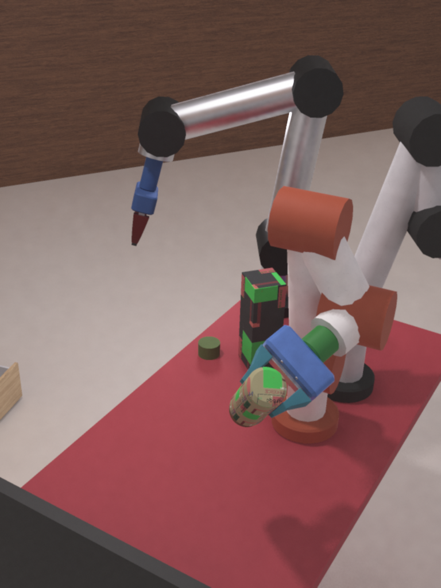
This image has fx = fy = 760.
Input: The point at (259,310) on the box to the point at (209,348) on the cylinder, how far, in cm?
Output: roughly 17.1 centimeters
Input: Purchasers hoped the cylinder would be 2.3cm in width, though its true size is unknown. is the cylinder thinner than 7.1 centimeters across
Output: Yes.
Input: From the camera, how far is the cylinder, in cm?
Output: The camera is 169.9 centimeters from the cylinder.
